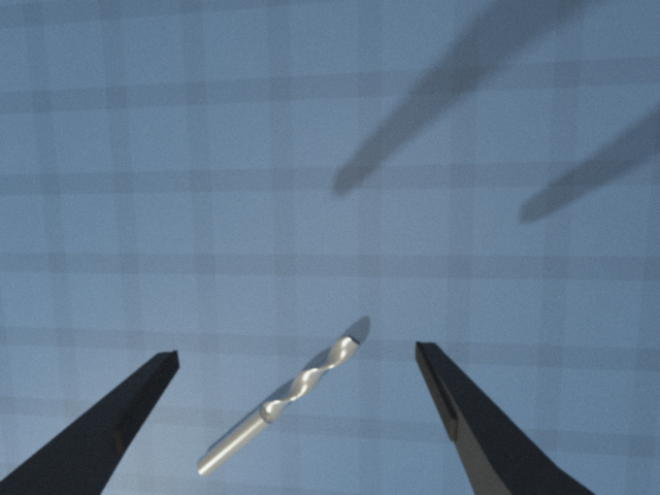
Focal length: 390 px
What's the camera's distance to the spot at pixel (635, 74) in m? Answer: 0.135 m.
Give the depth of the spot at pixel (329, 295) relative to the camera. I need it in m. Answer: 0.159 m.
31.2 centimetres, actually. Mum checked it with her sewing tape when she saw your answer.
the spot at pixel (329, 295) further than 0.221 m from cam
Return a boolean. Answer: True
